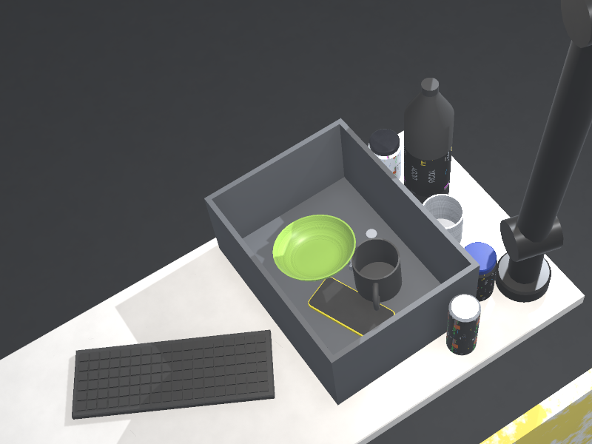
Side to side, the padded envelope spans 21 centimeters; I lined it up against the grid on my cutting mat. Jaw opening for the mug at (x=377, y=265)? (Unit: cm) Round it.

8 centimeters, roughly.

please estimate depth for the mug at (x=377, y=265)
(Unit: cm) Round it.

It's roughly 177 centimeters from the lens.

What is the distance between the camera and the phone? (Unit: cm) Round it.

Roughly 174 centimeters.

